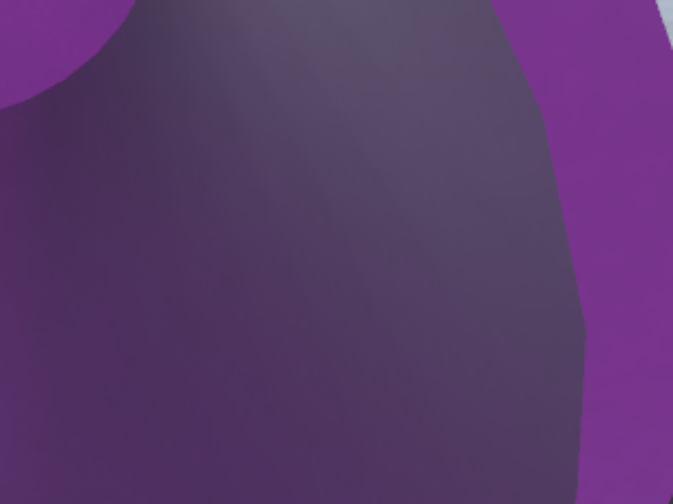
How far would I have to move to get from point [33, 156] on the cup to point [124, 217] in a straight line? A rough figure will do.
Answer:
2 cm.
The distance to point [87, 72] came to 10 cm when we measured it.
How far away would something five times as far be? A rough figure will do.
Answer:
50 cm.
